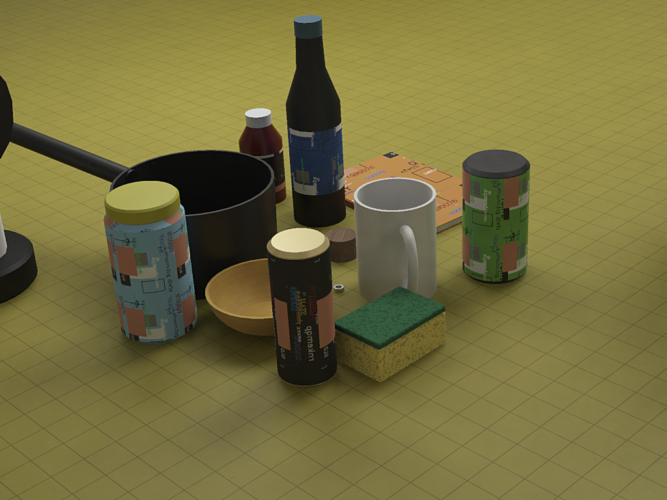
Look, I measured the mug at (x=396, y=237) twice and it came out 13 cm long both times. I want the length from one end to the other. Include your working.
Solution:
Actual size = 13.0 cm (as stated)
There's nothing to calculate: the length is 13.0 cm.
